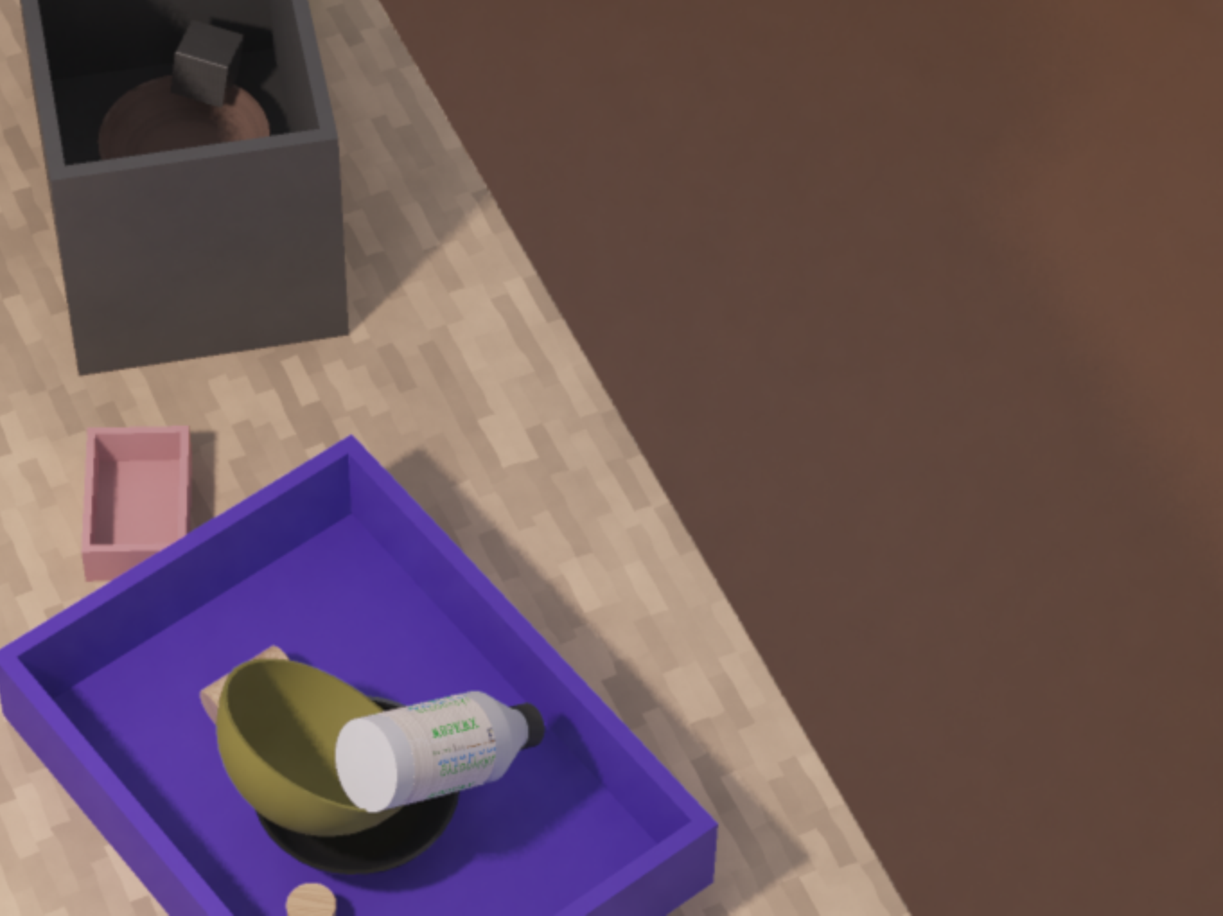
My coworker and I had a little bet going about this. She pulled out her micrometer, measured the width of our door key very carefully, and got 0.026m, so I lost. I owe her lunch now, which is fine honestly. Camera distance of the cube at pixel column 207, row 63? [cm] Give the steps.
Actual span ≈ 4.8 cm
Opposite edges: (175, 54), (237, 72)
Span in pixels = sqrt((237 - 175)^2 + (72 - 54)^2) = 65 px
Focal length ≈ 3970 px
Depth = focal length * actual span / span in pixels = 3970 * 4.8 / 65 = 293.2 cm
